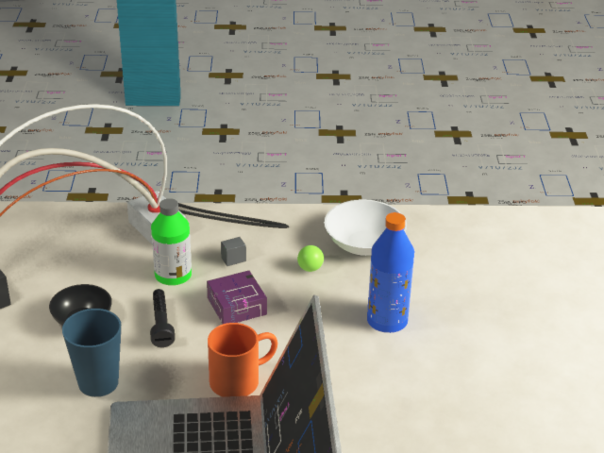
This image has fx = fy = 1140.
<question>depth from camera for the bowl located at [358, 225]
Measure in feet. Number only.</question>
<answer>6.7</answer>
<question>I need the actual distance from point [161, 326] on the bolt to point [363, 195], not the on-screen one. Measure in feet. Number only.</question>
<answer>5.5</answer>
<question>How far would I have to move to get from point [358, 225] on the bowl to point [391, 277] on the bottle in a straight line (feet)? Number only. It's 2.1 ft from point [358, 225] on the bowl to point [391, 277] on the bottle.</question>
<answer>2.1</answer>
